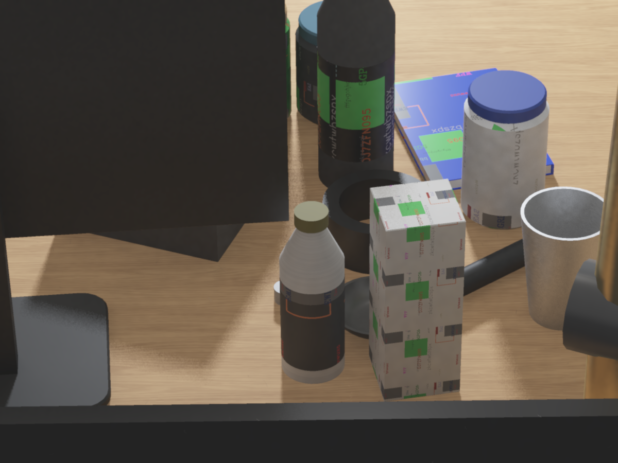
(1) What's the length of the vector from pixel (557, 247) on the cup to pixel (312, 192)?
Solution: 0.34 m
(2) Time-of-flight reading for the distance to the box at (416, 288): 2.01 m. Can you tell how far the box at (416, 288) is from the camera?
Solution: 2.01 m
